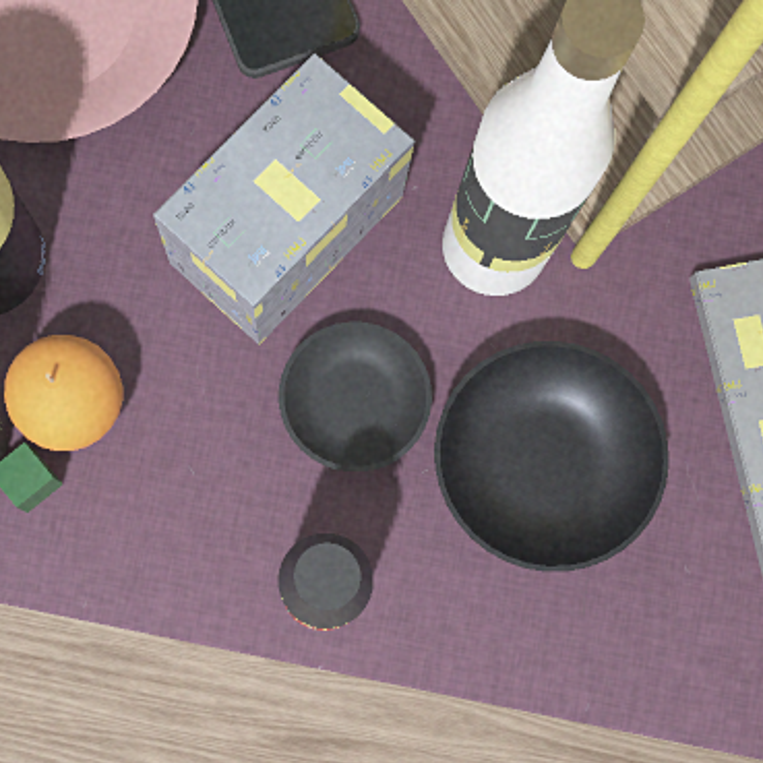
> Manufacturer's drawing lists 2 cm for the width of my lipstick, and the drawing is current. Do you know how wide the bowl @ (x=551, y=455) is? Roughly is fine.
I'd put it at 12 cm.
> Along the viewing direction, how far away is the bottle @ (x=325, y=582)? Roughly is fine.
I'd estimate 50 cm.
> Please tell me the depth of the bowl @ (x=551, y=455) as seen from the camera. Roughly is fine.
I'd say 61 cm.
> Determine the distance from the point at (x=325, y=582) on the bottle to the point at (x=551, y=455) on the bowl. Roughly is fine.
Around 18 cm.
